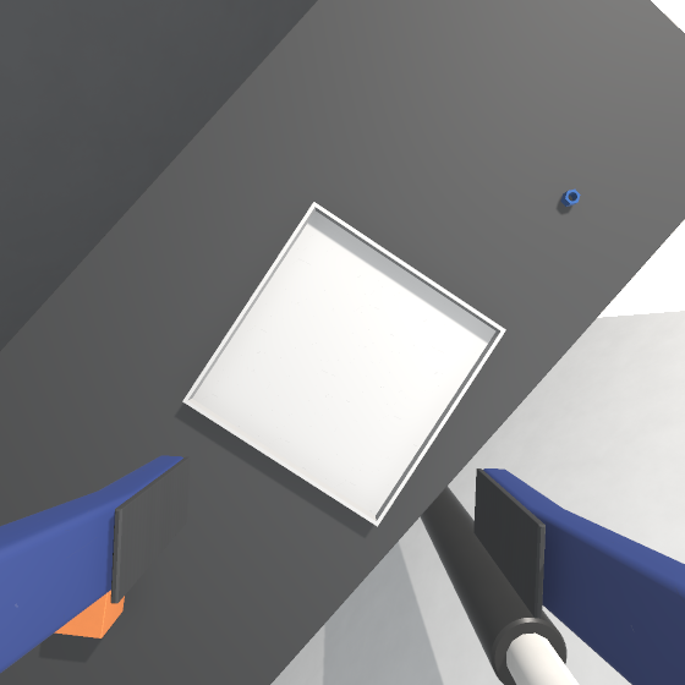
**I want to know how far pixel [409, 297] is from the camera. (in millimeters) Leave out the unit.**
405

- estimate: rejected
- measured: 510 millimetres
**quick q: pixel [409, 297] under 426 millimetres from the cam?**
no

